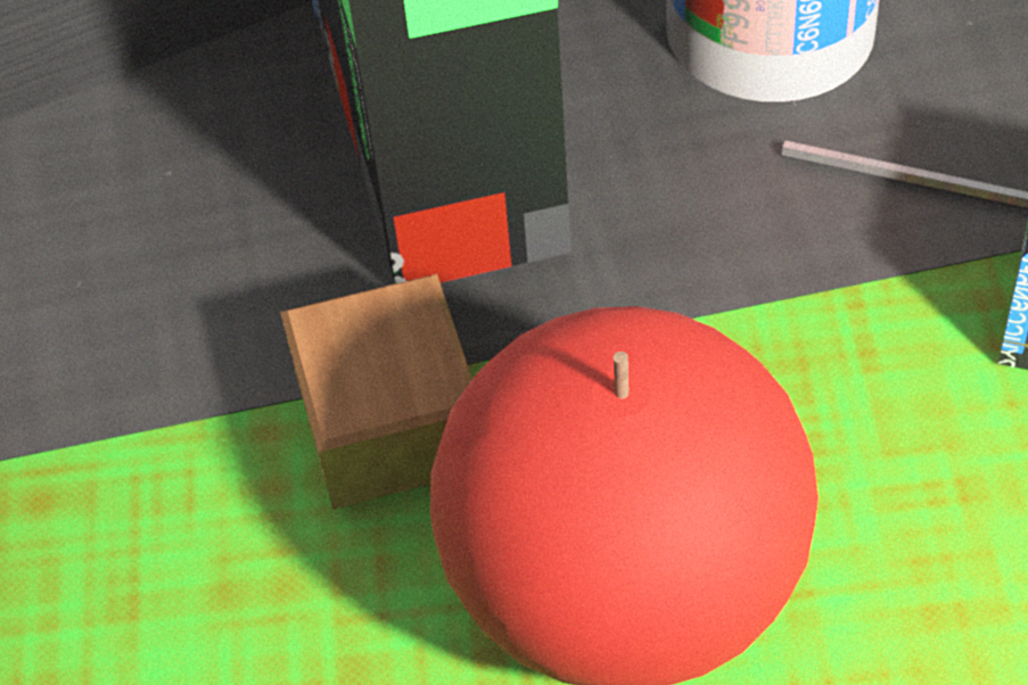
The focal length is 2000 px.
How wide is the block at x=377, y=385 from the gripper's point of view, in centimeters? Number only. 3.3
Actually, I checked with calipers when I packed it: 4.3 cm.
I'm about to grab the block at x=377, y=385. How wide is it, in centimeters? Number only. 4.3
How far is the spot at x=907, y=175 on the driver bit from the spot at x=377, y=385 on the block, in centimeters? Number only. 18
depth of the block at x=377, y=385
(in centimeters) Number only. 52.3
